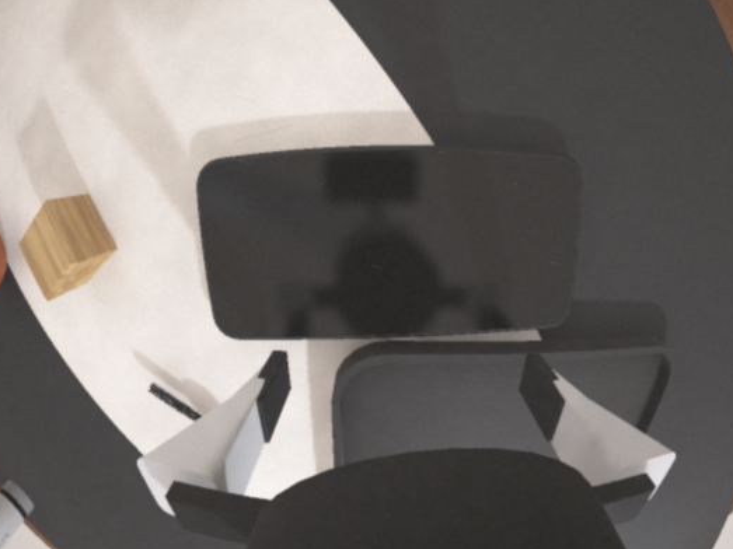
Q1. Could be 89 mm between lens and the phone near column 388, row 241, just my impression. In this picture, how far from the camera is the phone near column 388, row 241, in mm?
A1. 119 mm

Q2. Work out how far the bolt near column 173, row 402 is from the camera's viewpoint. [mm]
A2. 138 mm

